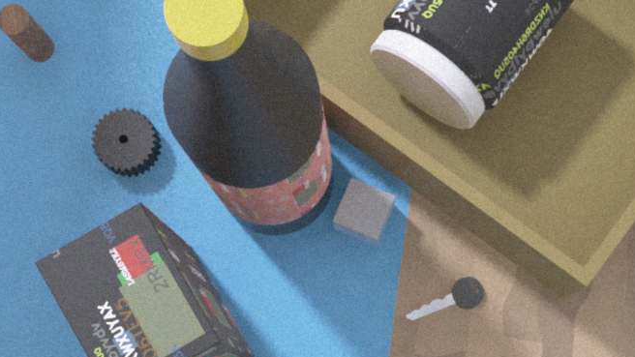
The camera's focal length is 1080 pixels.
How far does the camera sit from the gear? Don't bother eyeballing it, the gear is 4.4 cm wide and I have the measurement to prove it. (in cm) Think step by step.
Physical span ≈ 4.4 cm (your figure)
Opposite edges: (103, 119), (149, 165)
Span in the image = √((149 − 103)² + (165 − 119)²) = 65 px
Distance = focal length × physical span ÷ span in the image = 1080 × 4.4 ÷ 65 = 73.1 cm
